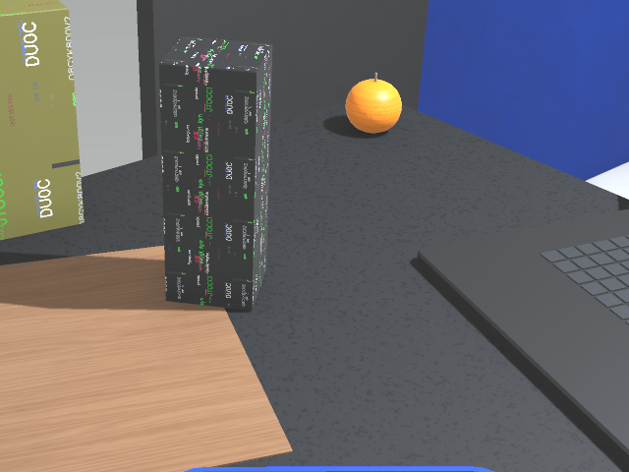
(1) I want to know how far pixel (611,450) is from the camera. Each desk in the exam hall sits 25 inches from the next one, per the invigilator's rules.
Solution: ~26.4 inches.
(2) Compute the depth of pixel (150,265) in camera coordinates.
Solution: ~33.6 inches.
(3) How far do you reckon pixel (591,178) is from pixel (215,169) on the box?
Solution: ~82.2 inches.
